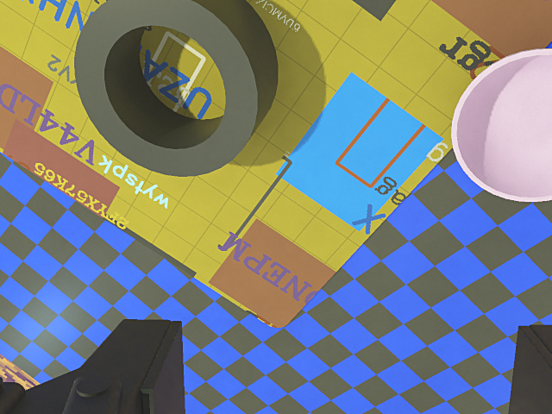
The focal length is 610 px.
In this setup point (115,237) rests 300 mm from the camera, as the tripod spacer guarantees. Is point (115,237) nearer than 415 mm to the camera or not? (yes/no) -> Yes.
